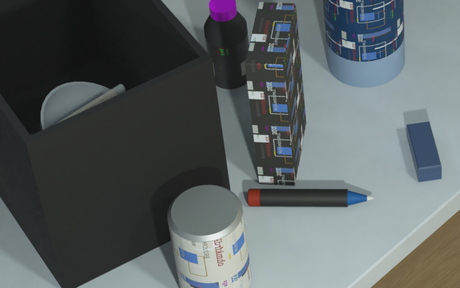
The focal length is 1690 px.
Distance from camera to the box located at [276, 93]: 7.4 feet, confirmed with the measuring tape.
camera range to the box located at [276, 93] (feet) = 7.4
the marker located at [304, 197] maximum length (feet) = 0.6
